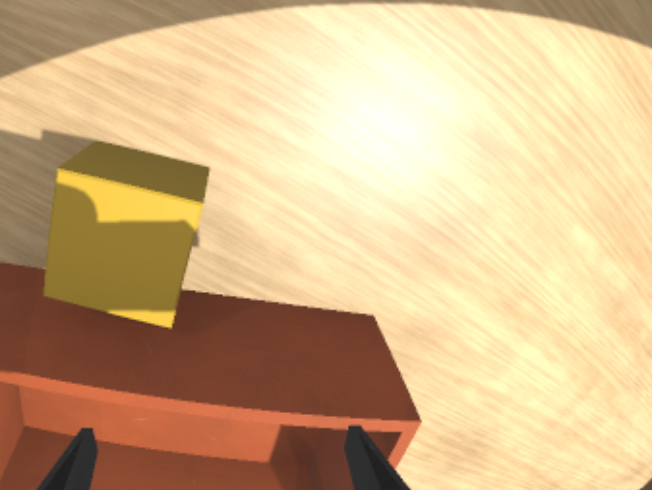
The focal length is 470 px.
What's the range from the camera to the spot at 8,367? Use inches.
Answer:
5.7
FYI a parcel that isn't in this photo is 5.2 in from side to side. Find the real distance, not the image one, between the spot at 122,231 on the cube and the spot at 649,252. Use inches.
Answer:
13.1
